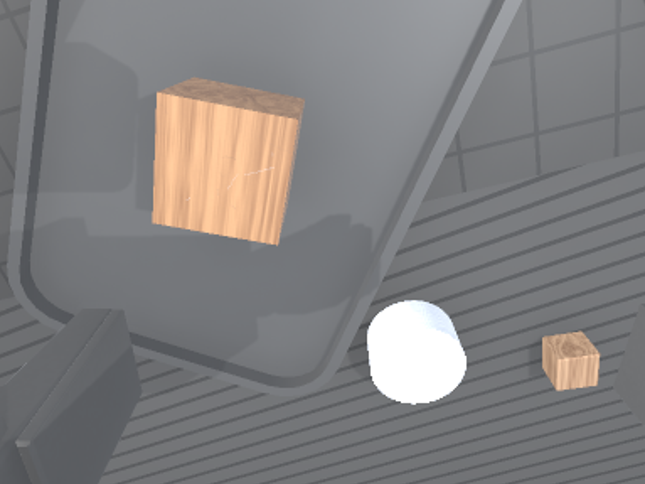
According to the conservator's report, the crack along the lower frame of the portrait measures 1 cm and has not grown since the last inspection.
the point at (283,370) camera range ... 25 cm.
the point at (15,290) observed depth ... 22 cm.
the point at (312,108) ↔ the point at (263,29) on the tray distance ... 3 cm.
